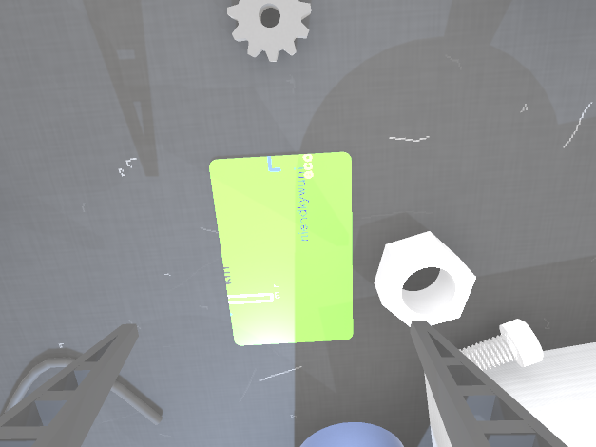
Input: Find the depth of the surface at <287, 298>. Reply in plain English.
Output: About 16.9 centimetres.
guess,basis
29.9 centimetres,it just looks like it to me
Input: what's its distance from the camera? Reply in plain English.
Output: It's roughly 16.9 centimetres from the lens.
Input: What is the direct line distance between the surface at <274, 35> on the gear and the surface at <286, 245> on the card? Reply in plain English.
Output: Around 7.8 centimetres.
